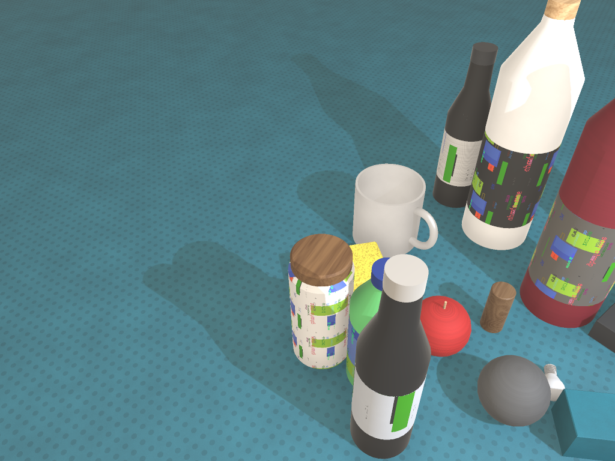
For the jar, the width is 58 mm.
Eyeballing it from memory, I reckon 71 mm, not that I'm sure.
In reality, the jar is 58 mm wide.
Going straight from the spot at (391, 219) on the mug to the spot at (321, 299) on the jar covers 203 mm.
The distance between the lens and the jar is 468 mm.
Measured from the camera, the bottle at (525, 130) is 563 mm away.
